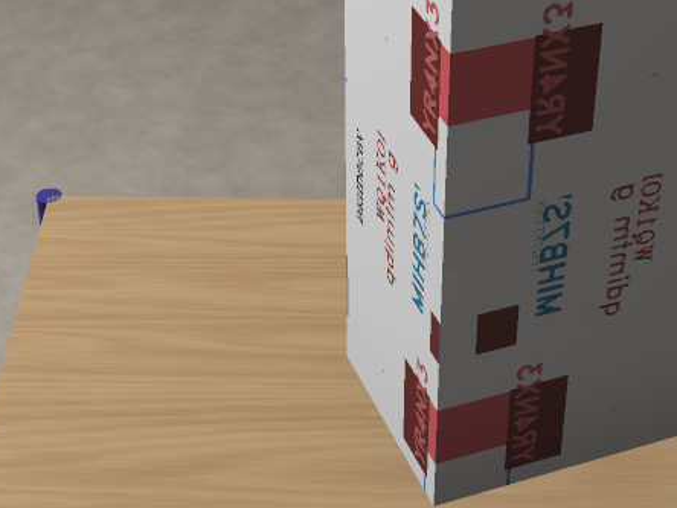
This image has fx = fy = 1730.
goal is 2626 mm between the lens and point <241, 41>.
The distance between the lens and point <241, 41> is 2855 mm.
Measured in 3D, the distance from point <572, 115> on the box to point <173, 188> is 2150 mm.
